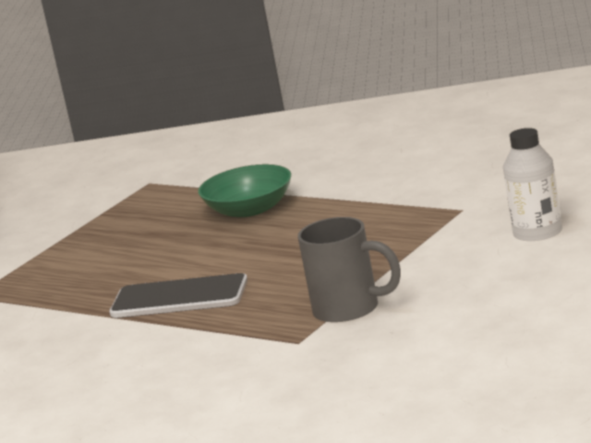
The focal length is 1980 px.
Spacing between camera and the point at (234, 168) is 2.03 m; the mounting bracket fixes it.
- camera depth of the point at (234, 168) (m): 2.03
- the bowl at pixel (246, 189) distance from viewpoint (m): 2.02
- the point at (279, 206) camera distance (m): 1.99
